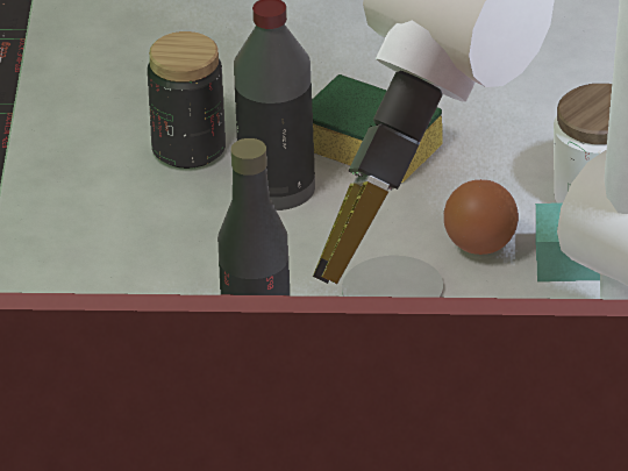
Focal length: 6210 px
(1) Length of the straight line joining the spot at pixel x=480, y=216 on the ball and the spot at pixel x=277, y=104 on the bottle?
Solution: ~0.21 meters.
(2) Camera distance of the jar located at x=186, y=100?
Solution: ~5.58 meters.
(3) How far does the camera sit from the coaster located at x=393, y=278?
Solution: ~5.48 meters.
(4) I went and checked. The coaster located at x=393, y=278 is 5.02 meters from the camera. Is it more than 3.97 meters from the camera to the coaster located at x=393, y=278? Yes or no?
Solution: Yes.
